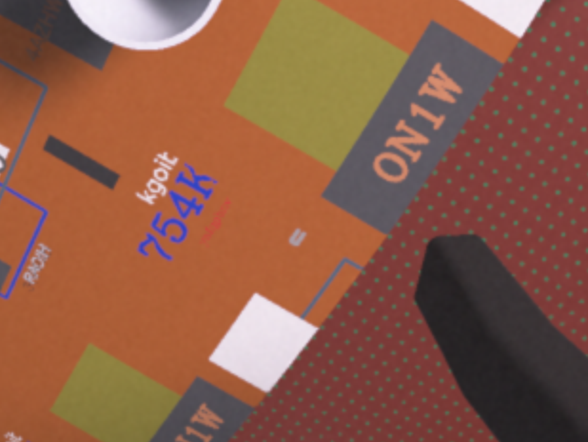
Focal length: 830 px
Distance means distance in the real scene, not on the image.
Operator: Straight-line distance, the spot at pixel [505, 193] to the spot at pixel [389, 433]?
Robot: 543 mm
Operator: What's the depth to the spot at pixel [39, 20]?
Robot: 424 mm
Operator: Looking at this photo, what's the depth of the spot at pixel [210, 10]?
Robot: 300 mm
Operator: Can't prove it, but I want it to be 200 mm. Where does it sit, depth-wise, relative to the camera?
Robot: 300 mm
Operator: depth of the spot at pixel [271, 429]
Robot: 1631 mm
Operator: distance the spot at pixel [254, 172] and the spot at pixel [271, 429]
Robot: 1263 mm
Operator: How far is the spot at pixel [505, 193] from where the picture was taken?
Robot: 1345 mm
